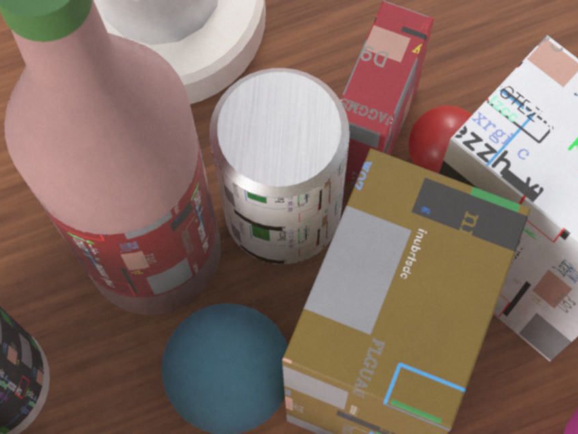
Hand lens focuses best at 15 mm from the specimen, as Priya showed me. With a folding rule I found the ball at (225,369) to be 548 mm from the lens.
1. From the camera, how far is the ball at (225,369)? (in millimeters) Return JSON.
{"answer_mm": 548}
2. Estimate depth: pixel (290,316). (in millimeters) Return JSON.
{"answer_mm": 624}
